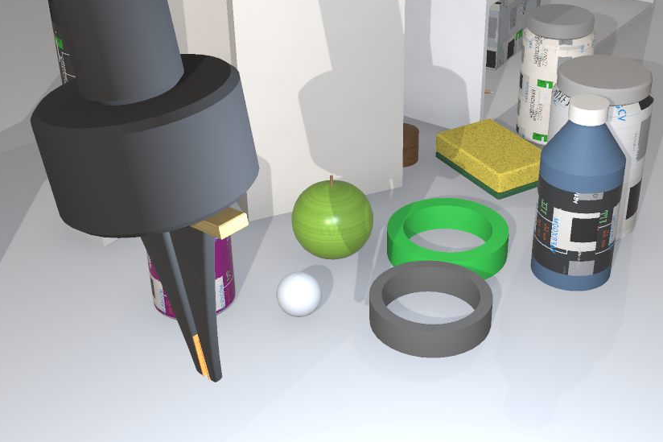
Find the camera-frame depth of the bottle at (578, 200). 30.8 inches
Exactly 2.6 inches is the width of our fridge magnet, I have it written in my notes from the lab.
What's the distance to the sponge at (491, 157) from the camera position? 38.2 inches
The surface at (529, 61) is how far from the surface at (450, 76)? 3.5 inches
